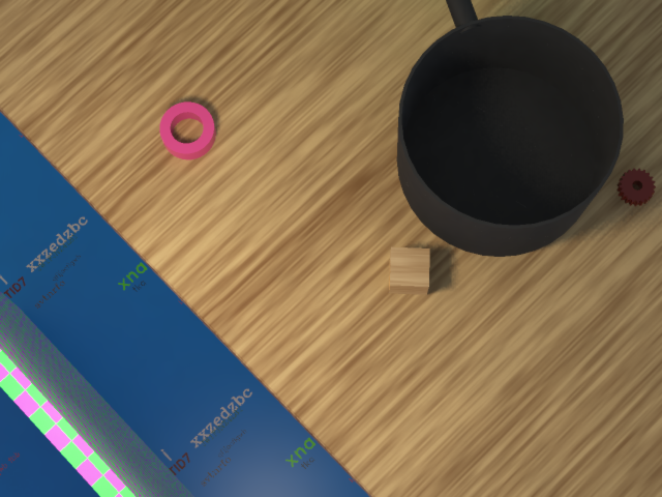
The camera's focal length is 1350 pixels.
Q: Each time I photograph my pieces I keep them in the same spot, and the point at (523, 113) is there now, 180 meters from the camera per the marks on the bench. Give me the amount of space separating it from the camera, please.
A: 180 meters can't be right. It looks like about 1.32 meters.
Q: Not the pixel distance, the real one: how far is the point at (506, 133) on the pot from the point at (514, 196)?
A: 0.06 meters
